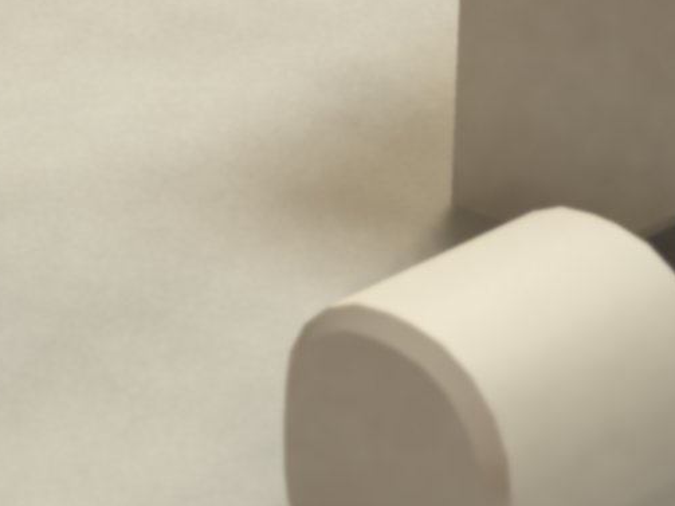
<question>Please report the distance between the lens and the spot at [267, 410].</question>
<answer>~0.401 m</answer>
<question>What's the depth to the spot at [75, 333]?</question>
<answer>~0.416 m</answer>
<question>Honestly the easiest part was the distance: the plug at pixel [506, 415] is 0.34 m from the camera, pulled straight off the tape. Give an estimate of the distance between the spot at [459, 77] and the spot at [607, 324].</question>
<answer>~0.089 m</answer>
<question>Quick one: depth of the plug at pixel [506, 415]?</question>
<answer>0.34 m</answer>
